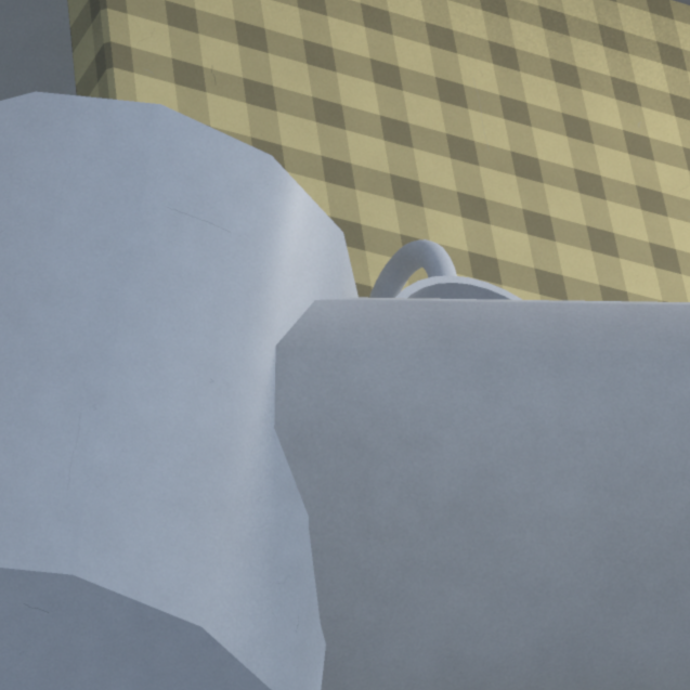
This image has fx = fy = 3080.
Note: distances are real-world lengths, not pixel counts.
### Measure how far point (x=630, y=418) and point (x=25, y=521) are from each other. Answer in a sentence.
My estimate is 4.5 inches.

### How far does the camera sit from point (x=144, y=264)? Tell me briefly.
20 inches.

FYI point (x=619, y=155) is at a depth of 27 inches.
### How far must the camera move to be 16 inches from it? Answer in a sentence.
Going by the figure you gave, it's 11 inches.

